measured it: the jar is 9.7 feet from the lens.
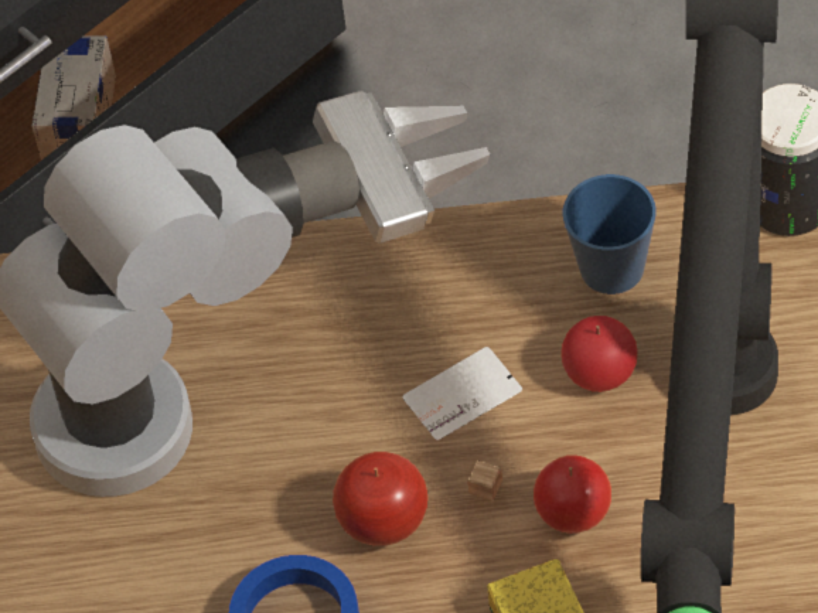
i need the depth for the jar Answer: 9.7 feet.
